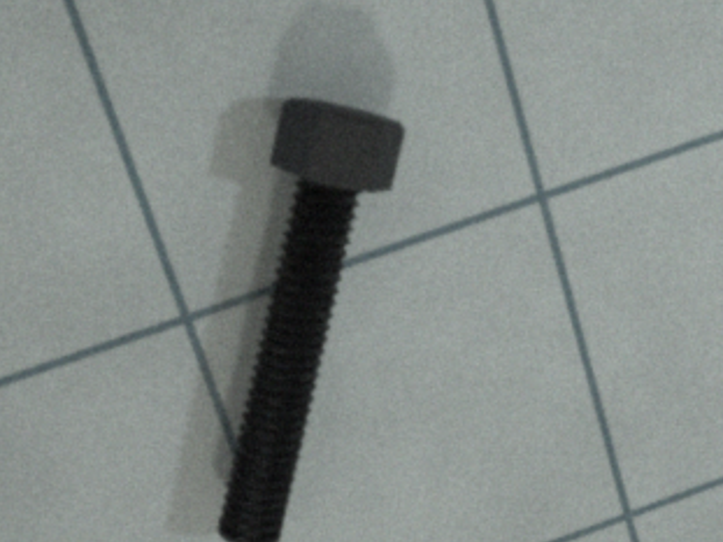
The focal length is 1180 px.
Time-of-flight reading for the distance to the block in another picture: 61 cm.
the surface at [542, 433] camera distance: 19 cm.
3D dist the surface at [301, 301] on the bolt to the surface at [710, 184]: 7 cm.
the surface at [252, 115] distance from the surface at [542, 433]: 7 cm.
